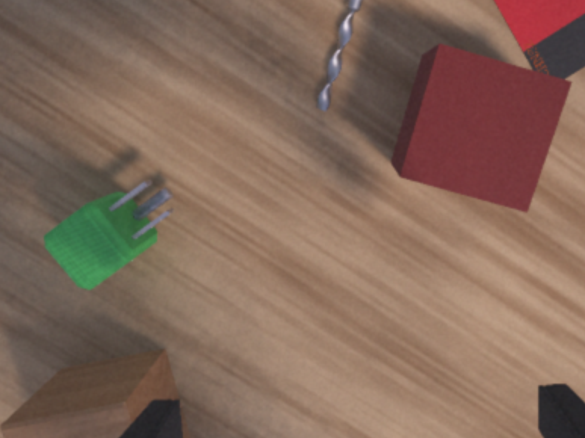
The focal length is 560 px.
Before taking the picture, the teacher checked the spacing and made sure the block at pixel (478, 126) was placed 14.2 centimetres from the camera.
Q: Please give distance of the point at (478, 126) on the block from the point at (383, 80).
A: approx. 4.4 centimetres
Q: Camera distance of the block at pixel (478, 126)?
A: 14.2 centimetres
